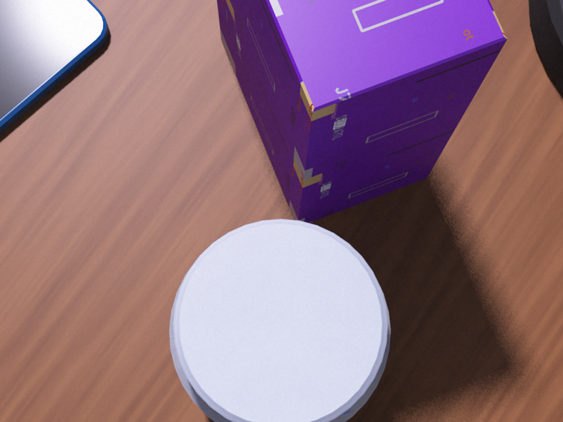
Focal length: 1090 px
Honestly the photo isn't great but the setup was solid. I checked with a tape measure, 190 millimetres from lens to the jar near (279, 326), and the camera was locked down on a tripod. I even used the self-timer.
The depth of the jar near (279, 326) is 190 millimetres.
